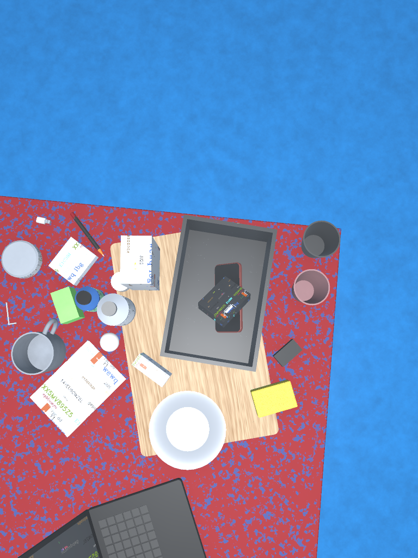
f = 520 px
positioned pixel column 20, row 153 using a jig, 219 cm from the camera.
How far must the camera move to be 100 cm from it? That comes to 119 cm.
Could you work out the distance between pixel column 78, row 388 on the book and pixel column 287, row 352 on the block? I get 48 cm.
